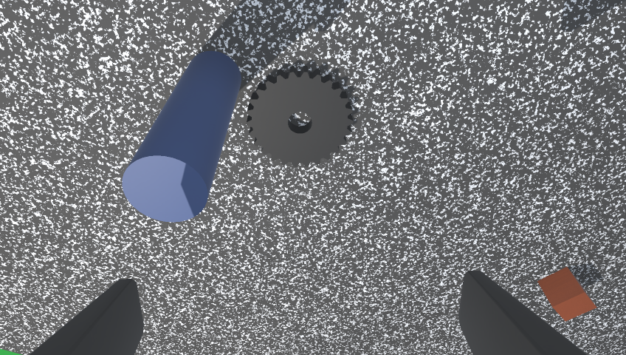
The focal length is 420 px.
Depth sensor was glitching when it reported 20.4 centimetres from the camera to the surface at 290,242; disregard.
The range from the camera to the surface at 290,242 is 24.5 centimetres.
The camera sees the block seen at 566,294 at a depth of 25.3 centimetres.
